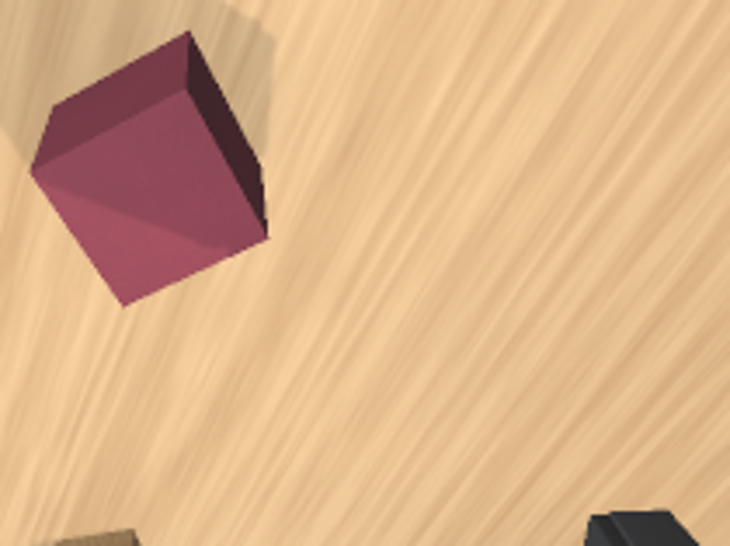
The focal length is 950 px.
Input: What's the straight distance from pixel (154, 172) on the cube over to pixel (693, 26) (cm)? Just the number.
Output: 10.5
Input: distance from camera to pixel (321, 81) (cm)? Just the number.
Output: 19.2
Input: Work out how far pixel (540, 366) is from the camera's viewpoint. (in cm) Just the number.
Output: 23.4
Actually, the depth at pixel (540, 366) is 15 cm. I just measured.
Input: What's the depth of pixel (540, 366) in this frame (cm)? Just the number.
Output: 15
